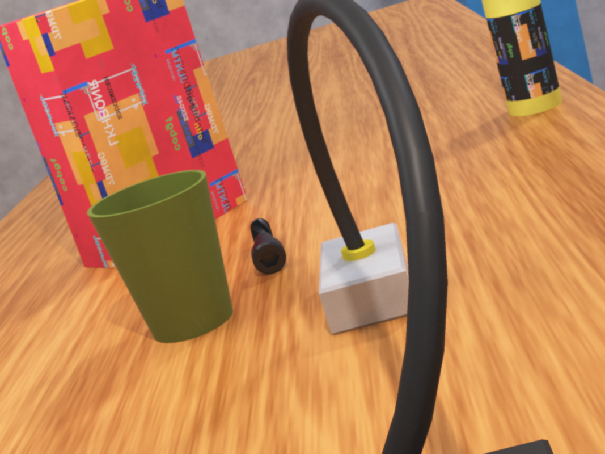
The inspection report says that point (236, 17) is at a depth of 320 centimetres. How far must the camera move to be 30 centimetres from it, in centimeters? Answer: That comes to 290 centimetres.
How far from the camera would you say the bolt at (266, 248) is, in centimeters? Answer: That's 70.6 centimetres.
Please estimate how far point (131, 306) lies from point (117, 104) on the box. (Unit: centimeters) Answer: It comes to 18.6 centimetres.
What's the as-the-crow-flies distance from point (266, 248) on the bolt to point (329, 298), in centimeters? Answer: Straight line: 14.4 centimetres.
